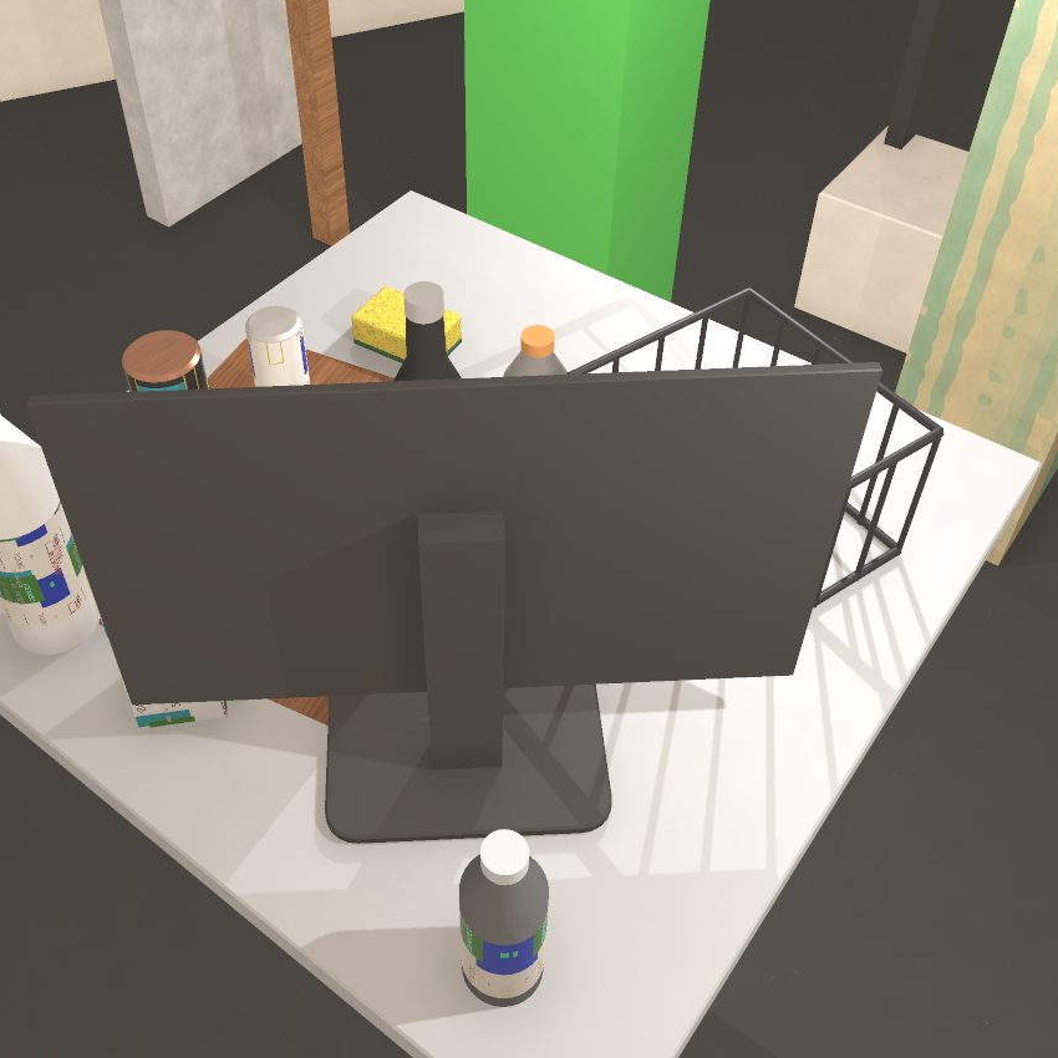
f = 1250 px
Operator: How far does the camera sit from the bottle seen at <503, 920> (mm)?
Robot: 775
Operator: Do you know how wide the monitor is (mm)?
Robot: 500
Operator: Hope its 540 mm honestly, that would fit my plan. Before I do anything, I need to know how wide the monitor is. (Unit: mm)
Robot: 500
